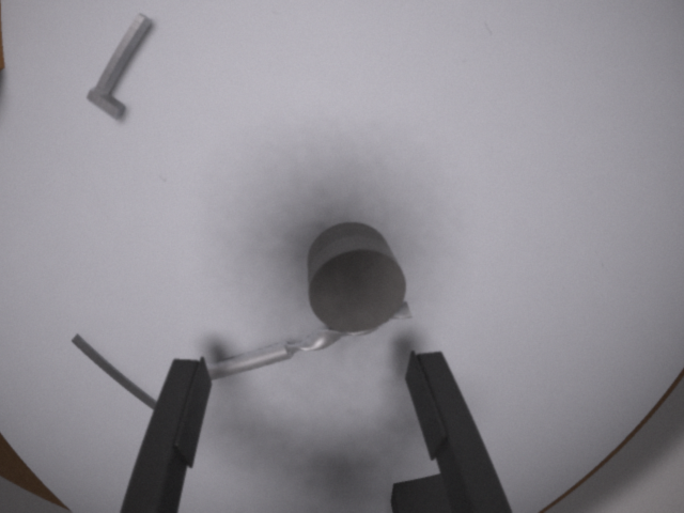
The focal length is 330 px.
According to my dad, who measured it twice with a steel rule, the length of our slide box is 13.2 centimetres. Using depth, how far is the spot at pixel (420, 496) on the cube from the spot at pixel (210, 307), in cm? 21.6 centimetres
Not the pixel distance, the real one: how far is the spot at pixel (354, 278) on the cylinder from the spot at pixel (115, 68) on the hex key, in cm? 10.4 centimetres
